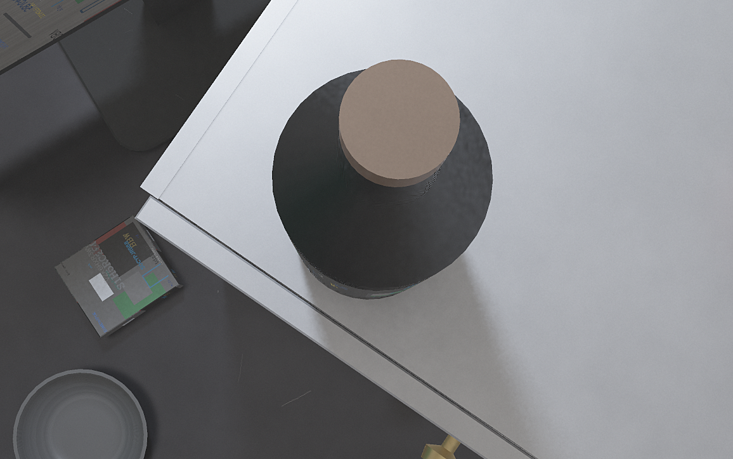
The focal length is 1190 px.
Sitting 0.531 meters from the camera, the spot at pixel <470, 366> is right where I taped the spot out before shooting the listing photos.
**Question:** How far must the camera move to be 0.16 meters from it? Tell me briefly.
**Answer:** That comes to 0.371 meters.

